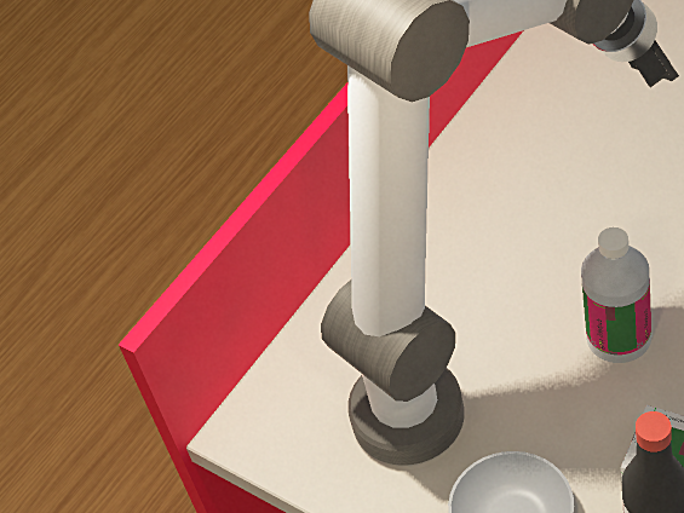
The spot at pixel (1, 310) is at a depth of 3 m.
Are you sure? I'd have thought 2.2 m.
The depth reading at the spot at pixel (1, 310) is 3 m.
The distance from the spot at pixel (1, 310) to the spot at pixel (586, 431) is 1.6 m.
